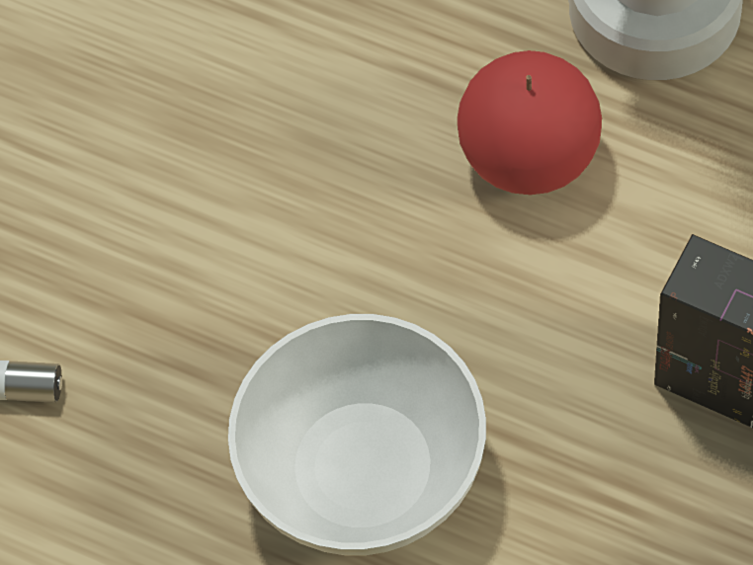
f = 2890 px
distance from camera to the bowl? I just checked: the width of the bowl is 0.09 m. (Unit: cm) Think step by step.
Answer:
Actual size = 9.0 cm (as stated)
Endpoints: (228, 434), (484, 434)
Apparent size = 484 - 228 = 256 px
Distance from the camera = focal length * actual size / apparent size = 2890 * 9.0 / 256 = 101.6 cm
